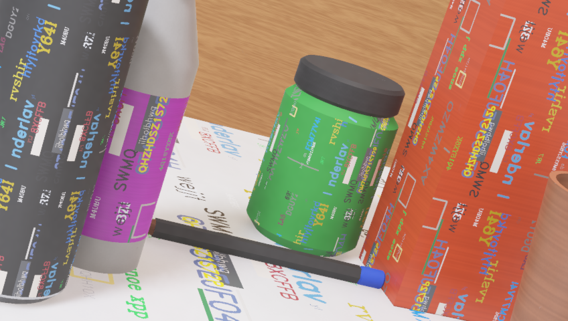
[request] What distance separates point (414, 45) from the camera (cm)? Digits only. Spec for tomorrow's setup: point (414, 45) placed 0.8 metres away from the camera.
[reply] 319.8
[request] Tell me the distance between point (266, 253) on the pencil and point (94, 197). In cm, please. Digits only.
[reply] 11.3
